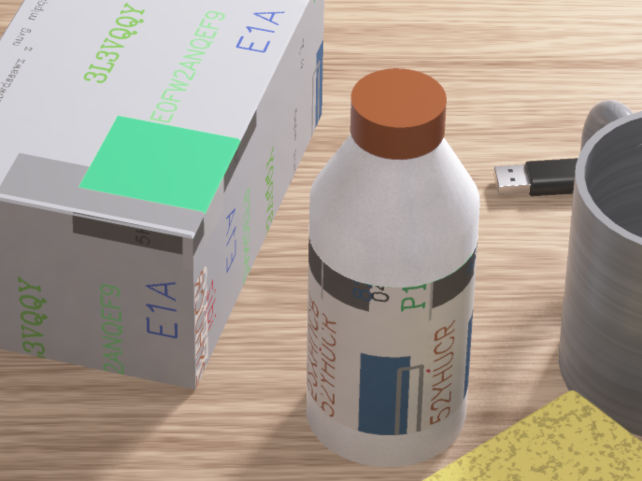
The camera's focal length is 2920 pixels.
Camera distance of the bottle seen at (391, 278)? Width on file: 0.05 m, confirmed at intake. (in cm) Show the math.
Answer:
Real size ≈ 5.0 cm (your figure)
Edges: (308, 265), (475, 269)
Size in the image = √((475 - 308)² + (269 - 265)²) = 167 px
Depth = focal length × real size / size in the image = 2920 × 5.0 / 167 = 87.4 cm
